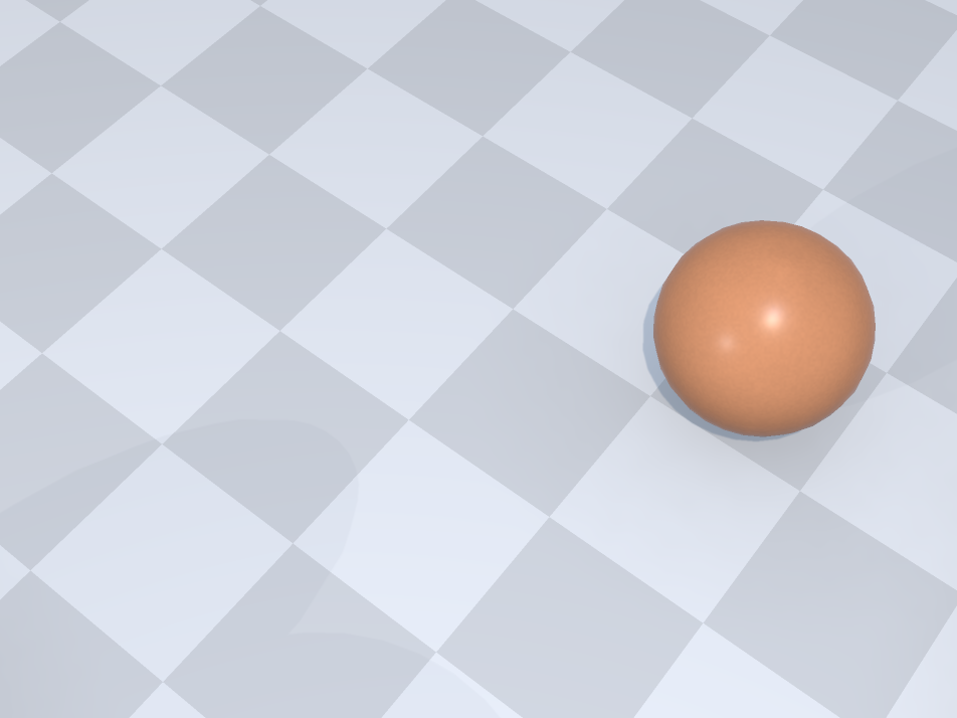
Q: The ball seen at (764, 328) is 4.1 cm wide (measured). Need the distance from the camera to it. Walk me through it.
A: Real span = 4.1 cm, as given
Opposite edges: (666, 279), (861, 377)
Span in pixels = √((861 - 666)² + (377 - 279)²) = 218 px
Focal length ≈ 1370 px
Depth = focal length · real span / span in pixels = 1370 · 4.1 / 218 = 25.8 cm
